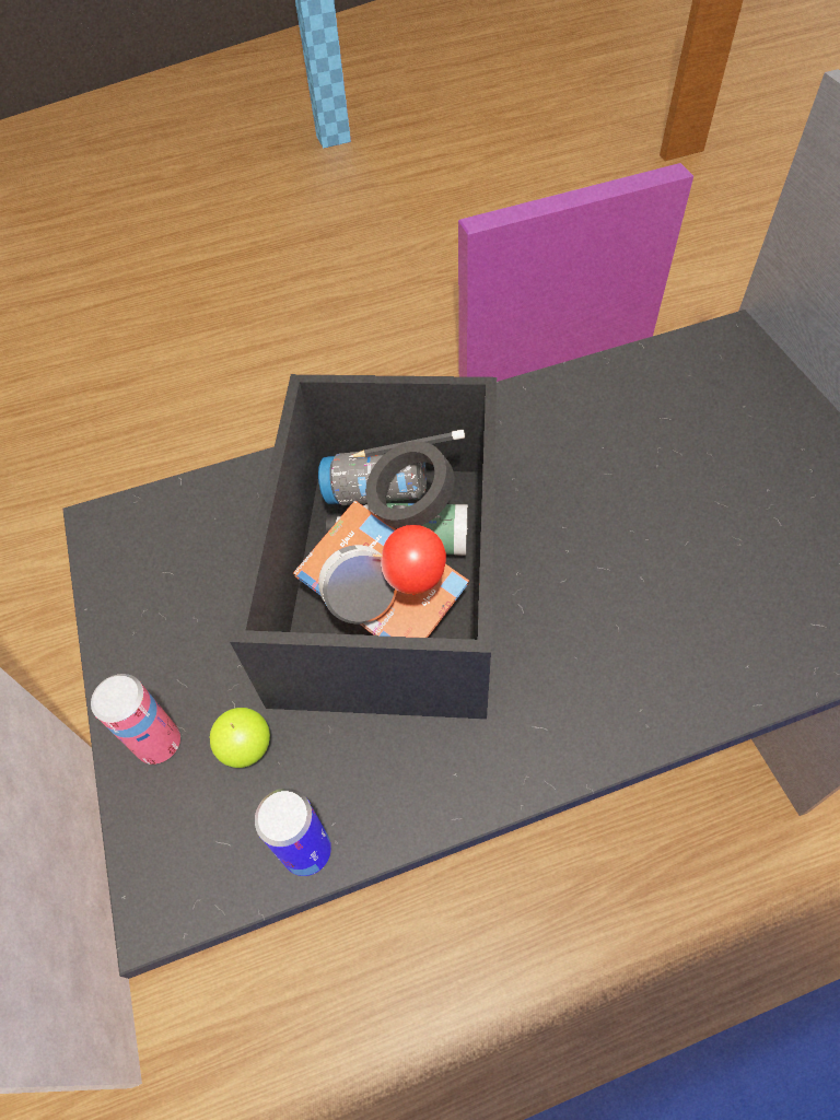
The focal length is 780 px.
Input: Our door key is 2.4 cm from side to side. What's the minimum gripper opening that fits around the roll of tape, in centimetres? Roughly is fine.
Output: 10 cm
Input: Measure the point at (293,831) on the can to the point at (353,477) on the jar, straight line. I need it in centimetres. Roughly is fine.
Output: 44 cm
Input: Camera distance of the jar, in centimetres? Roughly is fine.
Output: 97 cm
